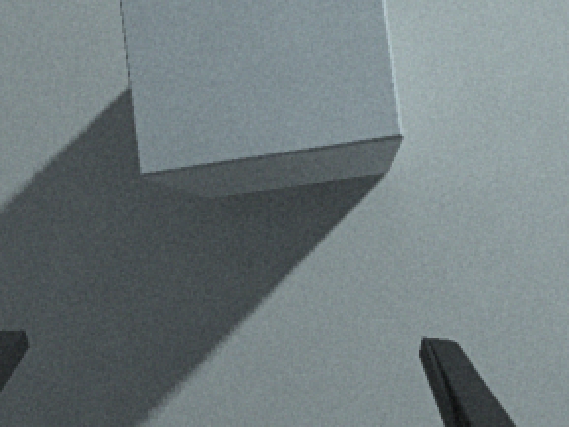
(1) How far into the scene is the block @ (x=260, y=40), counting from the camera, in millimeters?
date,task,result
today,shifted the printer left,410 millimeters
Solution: 90 millimeters
